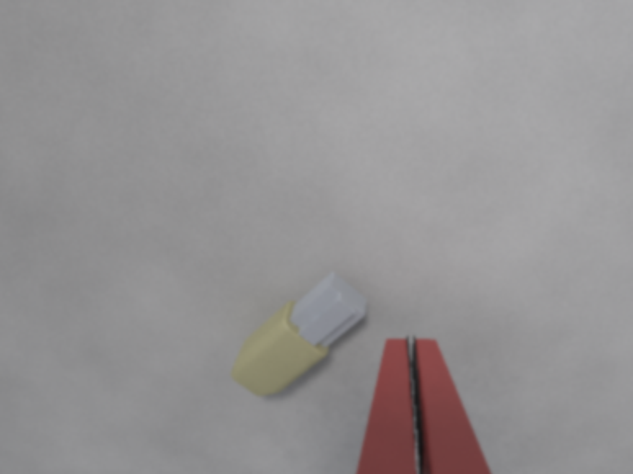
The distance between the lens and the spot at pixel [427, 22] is 11 centimetres.
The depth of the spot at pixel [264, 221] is 14 centimetres.
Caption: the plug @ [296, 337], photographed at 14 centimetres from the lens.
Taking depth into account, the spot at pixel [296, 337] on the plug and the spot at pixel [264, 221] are 3 centimetres apart.
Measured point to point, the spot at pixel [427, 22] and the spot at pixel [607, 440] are 13 centimetres apart.
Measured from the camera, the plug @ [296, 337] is 14 centimetres away.
